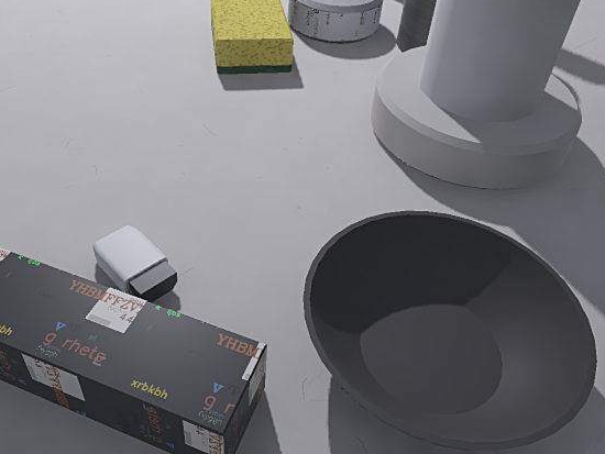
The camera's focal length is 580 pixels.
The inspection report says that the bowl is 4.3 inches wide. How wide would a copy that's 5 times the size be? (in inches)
21.5 inches
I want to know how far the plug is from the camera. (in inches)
roughly 10.2 inches
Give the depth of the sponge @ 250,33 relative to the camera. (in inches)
roughly 15.9 inches
